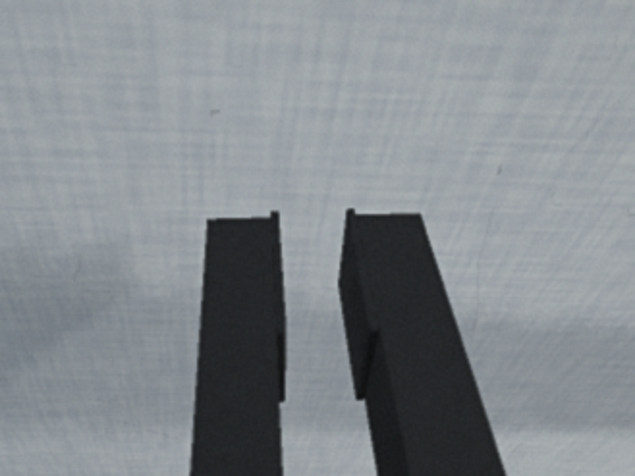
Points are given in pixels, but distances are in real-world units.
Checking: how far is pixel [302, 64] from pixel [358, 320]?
I'd say 7.7 cm.
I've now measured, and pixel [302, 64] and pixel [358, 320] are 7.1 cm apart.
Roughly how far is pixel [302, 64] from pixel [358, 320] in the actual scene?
7.1 cm
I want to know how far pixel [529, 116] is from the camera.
Depth: 15.7 cm.
